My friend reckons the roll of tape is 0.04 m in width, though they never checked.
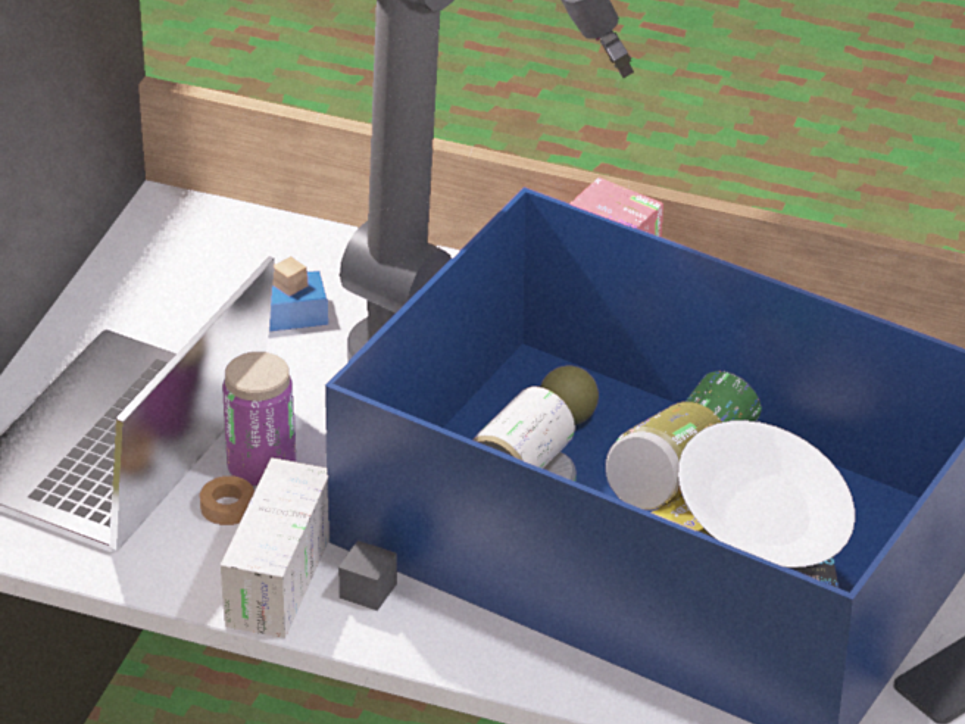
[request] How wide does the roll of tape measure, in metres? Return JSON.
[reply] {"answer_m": 0.05}
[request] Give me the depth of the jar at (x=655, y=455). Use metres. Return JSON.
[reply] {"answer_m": 3.14}
